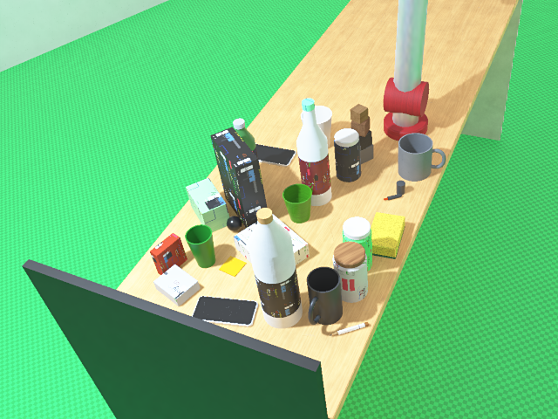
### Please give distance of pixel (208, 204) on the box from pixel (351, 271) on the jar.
~0.44m

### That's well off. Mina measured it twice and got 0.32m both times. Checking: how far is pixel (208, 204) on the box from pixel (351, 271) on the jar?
0.32m

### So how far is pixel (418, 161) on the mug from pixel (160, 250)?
~0.5m

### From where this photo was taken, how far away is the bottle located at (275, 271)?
~0.87m

